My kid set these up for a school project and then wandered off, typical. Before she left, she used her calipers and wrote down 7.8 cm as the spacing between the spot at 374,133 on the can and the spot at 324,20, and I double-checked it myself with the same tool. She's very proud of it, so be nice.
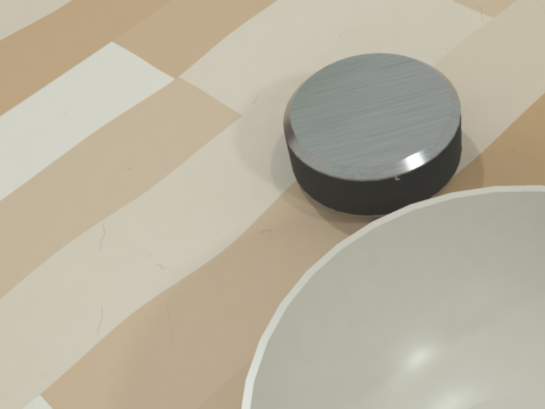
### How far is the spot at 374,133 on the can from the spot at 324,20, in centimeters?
7.8 cm

